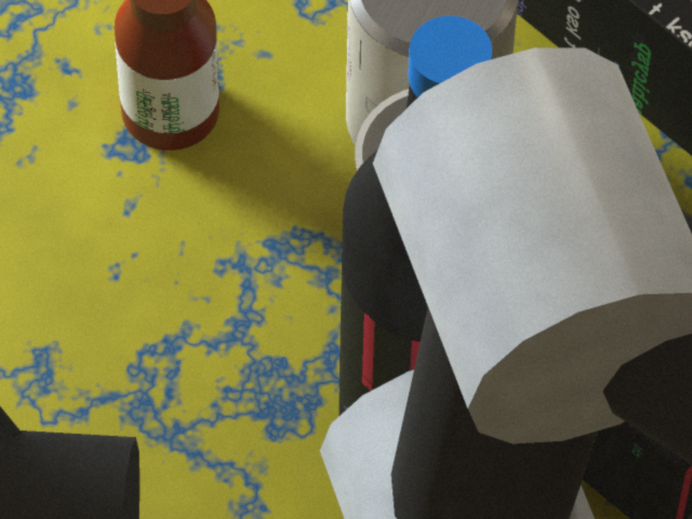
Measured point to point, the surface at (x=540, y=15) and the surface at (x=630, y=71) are 5.7 cm apart.
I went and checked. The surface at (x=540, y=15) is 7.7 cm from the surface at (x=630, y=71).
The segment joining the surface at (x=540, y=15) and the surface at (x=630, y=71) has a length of 7.7 cm.
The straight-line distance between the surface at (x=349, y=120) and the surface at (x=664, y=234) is 69.7 cm.
